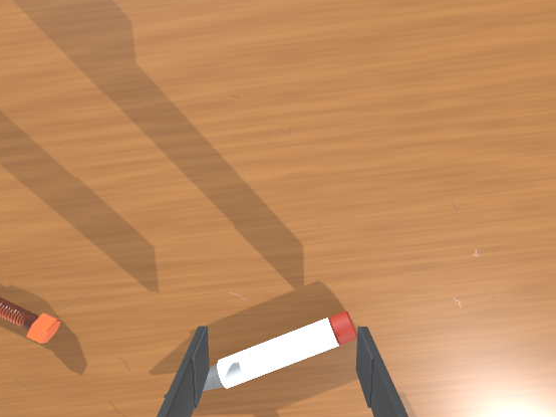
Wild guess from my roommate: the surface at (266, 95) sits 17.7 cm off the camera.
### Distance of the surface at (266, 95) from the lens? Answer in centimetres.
Approximately 17.1 cm.

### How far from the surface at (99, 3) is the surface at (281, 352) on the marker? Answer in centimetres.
That's roughly 17.9 cm.

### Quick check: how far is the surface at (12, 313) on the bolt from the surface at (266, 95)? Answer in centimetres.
Somewhere around 16.1 cm.

